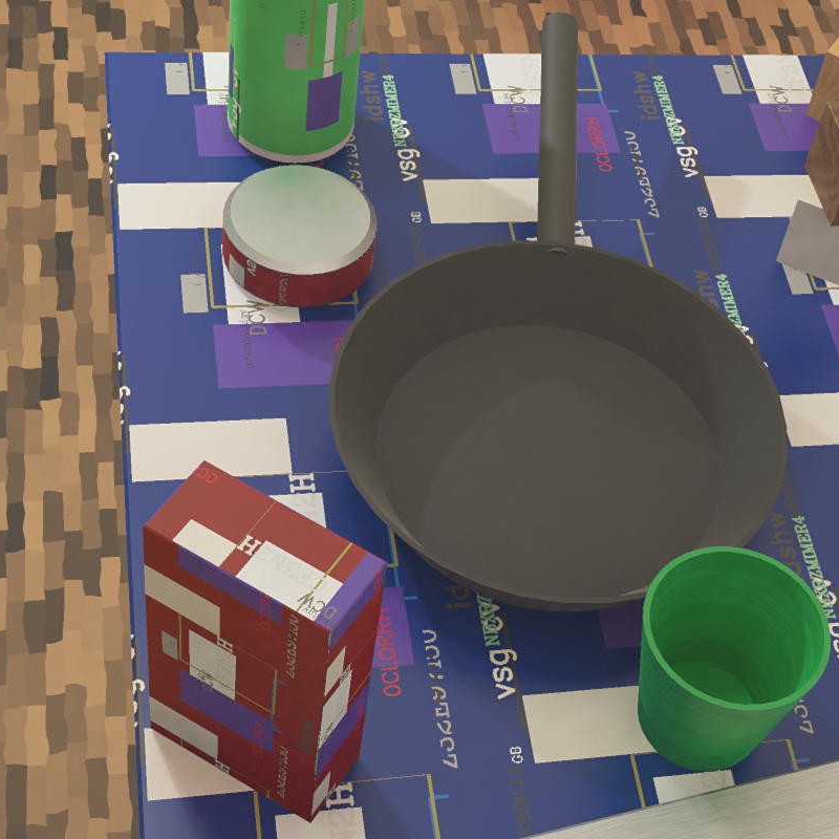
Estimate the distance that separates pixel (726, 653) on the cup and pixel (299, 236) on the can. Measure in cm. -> Taking depth into account, pixel (726, 653) on the cup and pixel (299, 236) on the can are 32.9 centimeters apart.
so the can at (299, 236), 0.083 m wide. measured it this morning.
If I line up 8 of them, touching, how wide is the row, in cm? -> It works out to 66.4 centimeters.
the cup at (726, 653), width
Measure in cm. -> Measured across, the cup at (726, 653) comes to 8.5 centimeters.
